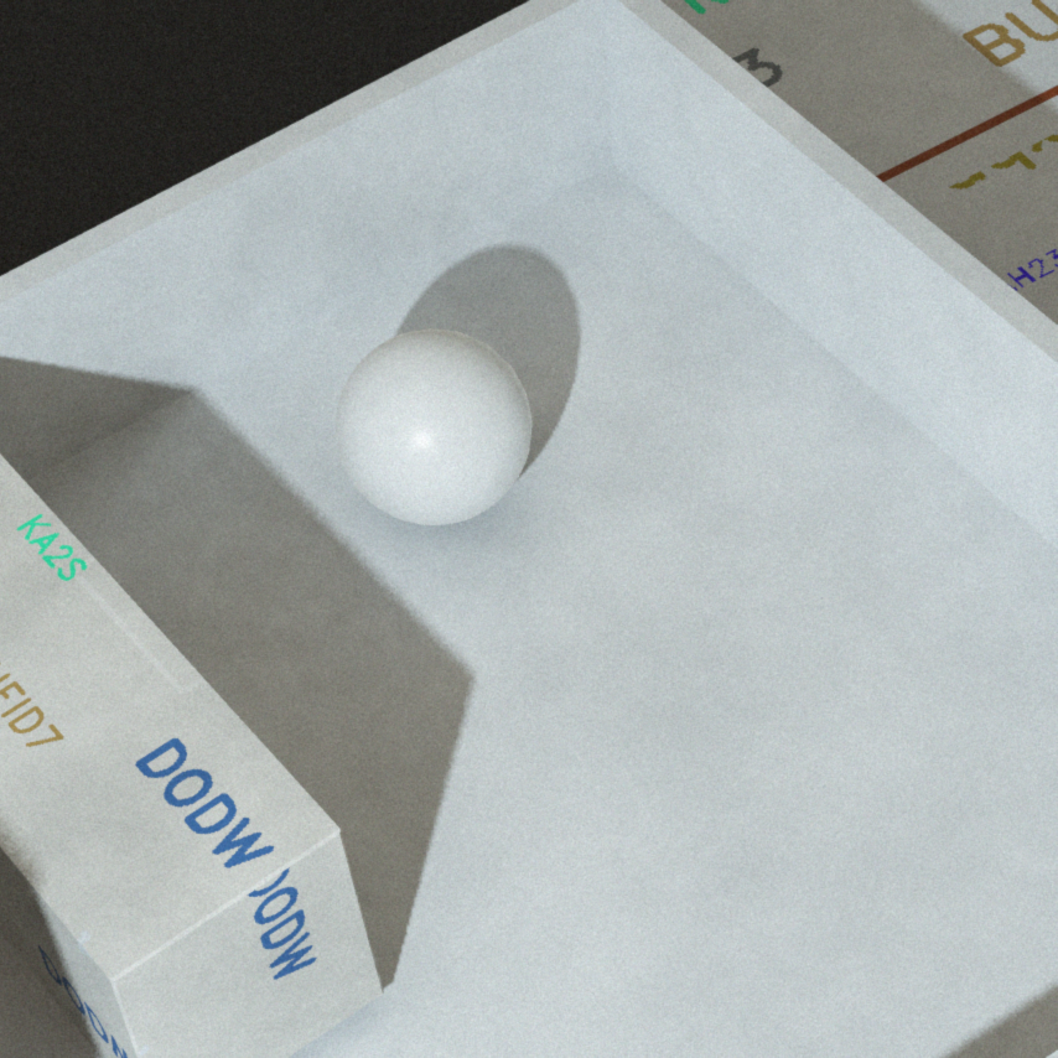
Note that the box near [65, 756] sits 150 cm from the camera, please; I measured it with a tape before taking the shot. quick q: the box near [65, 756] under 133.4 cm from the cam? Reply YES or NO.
NO

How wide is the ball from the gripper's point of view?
7.7 cm

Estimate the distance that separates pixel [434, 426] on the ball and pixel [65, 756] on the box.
23.5 cm

